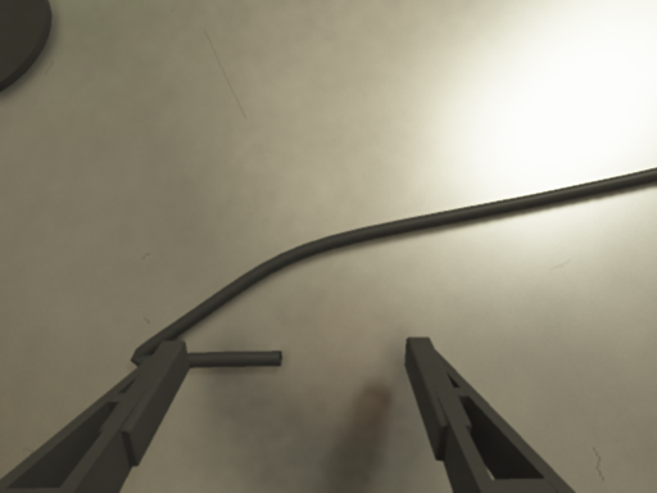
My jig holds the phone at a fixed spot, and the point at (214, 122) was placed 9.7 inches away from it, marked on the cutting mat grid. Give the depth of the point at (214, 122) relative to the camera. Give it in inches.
9.7 inches.
